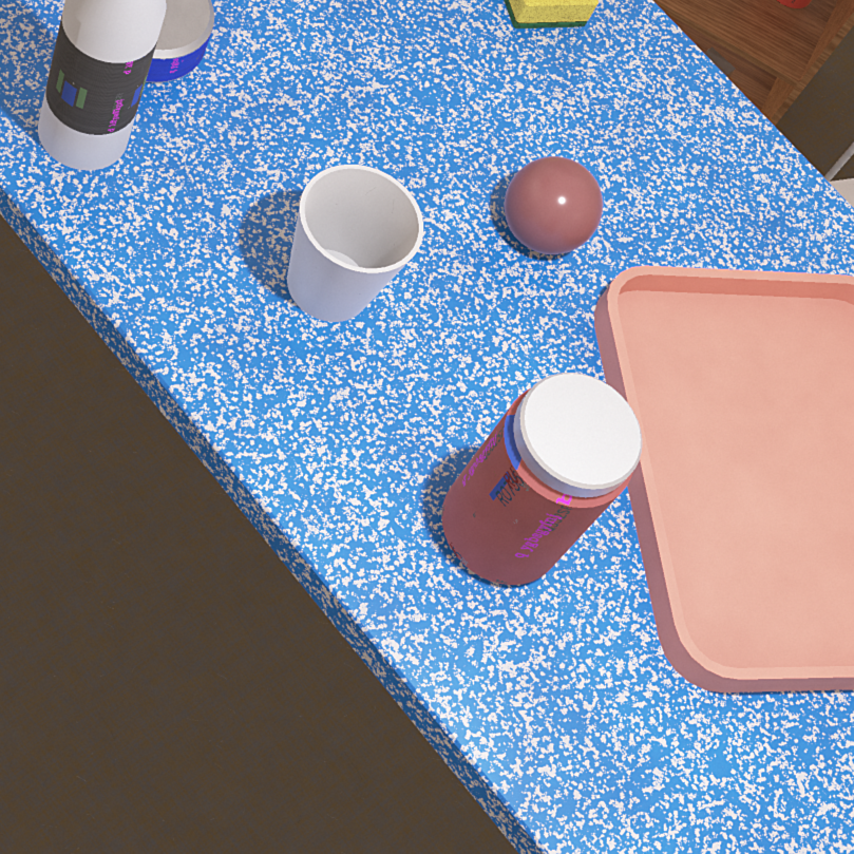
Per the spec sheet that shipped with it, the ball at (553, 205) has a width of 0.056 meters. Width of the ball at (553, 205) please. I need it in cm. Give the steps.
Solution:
Real size = 5.6 cm (given)
Answer: 5.6 cm
